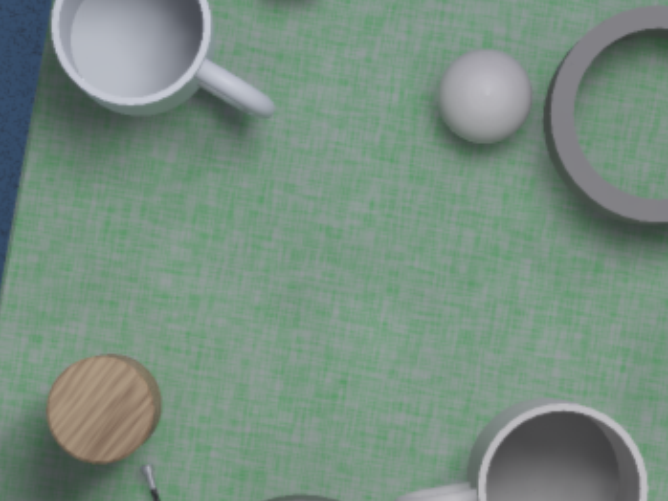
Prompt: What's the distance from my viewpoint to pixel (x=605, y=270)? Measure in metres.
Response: 1.53

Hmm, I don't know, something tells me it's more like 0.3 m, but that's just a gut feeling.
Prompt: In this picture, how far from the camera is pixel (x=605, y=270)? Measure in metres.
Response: 1.53

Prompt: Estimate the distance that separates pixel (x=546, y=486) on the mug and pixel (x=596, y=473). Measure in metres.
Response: 0.02

